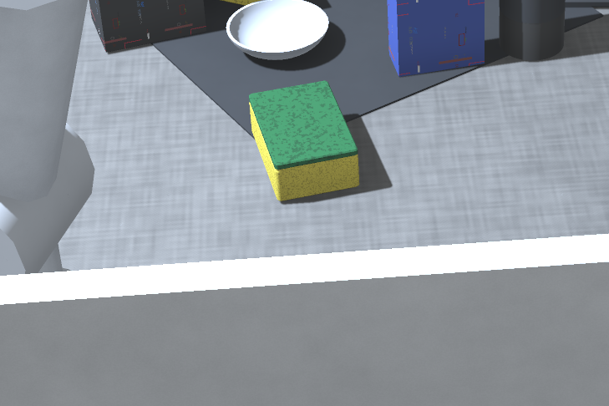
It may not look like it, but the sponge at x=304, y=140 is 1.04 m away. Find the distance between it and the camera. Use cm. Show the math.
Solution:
Distance from the camera = 104.0 cm, as given
There's nothing to calculate: the depth is 104.0 cm.
